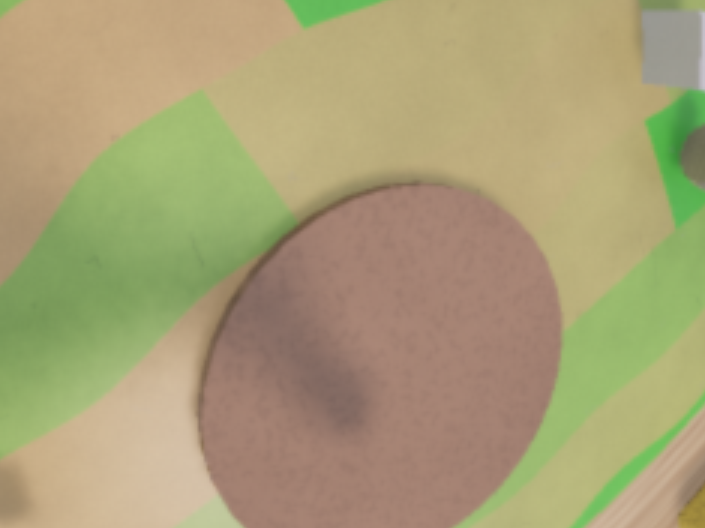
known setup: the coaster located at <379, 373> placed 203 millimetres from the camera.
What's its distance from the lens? 203 millimetres.
